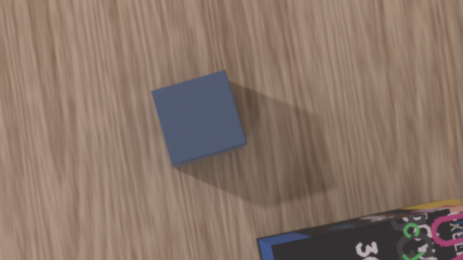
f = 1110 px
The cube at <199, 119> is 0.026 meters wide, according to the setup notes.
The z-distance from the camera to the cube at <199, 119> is 0.375 meters.
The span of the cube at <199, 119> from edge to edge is 0.026 meters.
